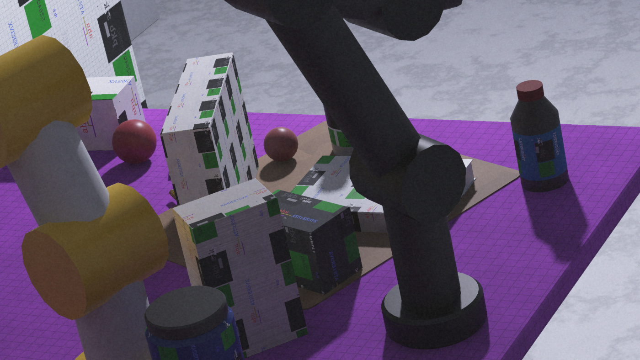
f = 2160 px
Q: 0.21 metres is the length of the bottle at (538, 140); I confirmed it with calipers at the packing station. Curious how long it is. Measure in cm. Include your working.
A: Physical span ≈ 21.0 cm (your figure)
Answer: 21.0 cm
